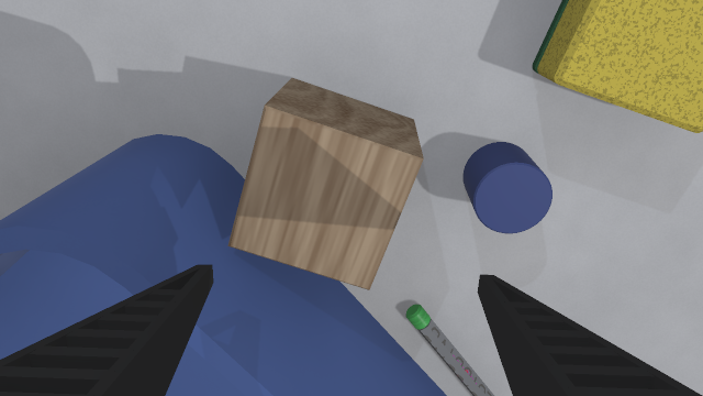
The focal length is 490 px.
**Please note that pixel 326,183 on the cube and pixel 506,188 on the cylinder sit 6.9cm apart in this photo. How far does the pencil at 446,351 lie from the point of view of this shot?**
approximately 23.4cm

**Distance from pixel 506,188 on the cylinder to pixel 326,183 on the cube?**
6.9cm

